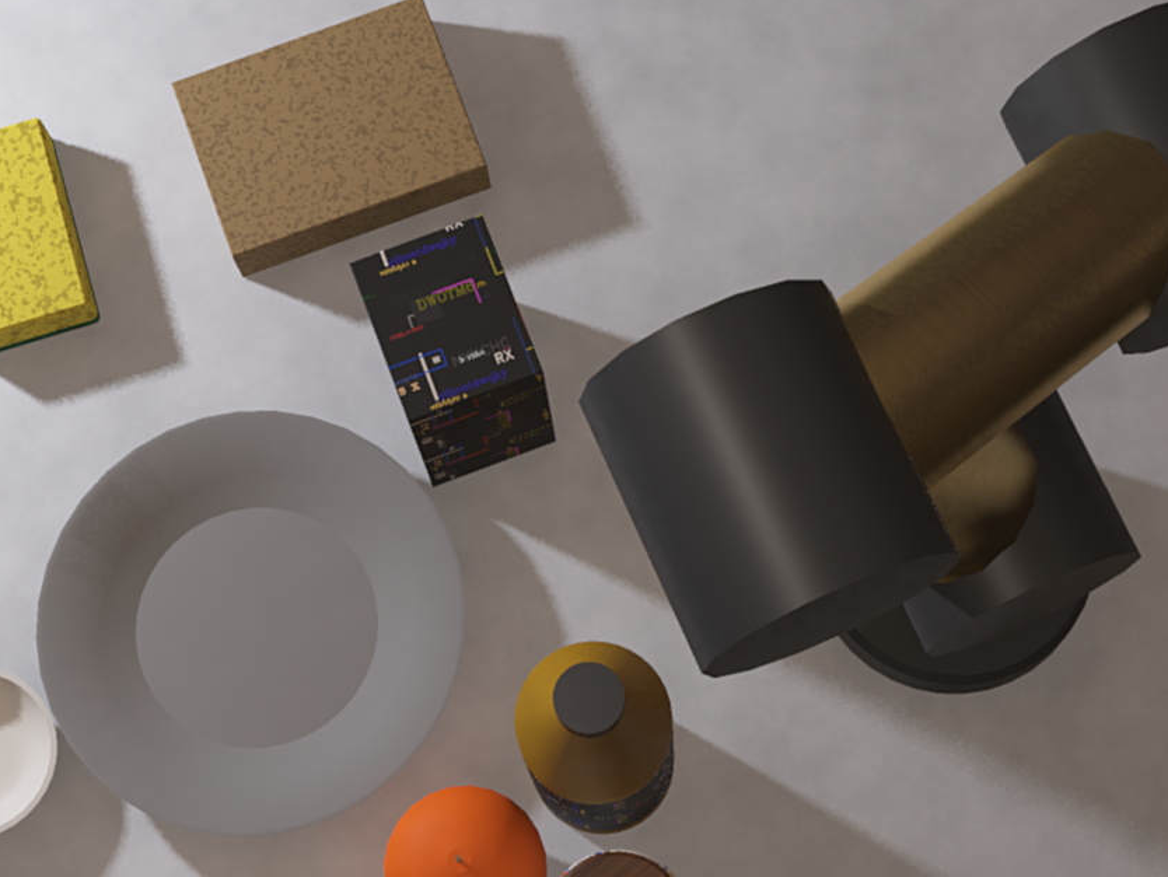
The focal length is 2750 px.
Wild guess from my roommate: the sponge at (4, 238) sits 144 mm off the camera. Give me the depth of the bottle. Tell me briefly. The depth at the bottle is 1146 mm.
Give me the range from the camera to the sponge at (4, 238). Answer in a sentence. The camera is separated from the sponge at (4, 238) by 1382 mm.
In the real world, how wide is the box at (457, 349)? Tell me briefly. The box at (457, 349) has a width of 64 mm.
